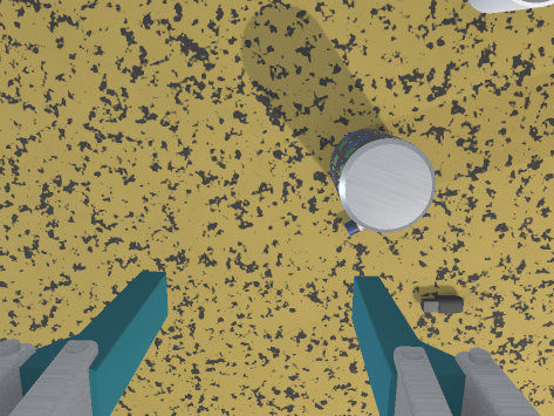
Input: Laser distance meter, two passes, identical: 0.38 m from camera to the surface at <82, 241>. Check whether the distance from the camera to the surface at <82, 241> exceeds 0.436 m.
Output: no
